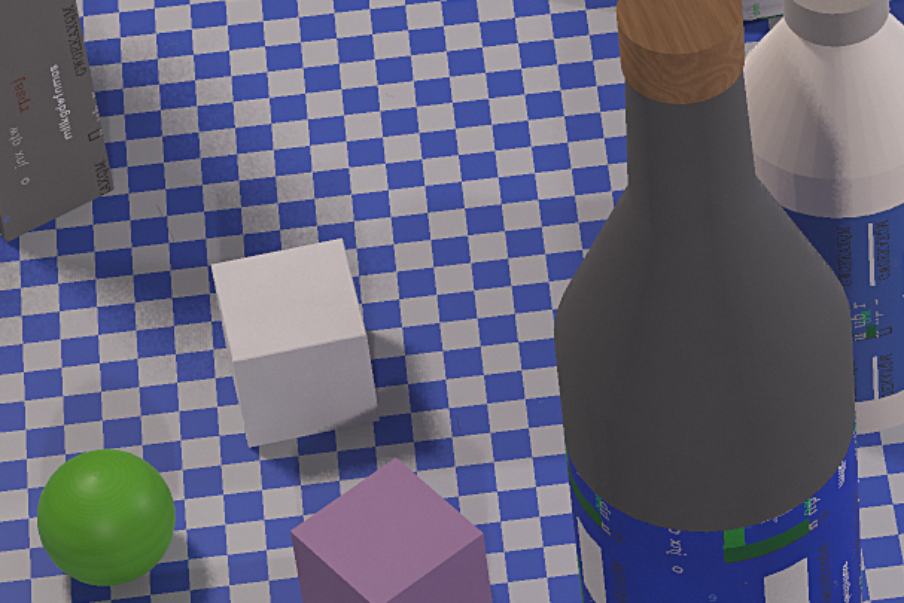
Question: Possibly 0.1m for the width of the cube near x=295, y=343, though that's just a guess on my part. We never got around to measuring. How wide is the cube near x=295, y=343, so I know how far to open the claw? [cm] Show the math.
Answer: Distance from the camera ~ 145.8 cm
Endpoints: (228, 356), (363, 328)
Apparent size = sqrt((363 - 228)**2 + (356 - 328)**2) = 138 px
Focal length ~ 4960 px
Physical size = distance from the camera * apparent size / focal length = 145.8 * 138 / 4960 = 4.1 cm
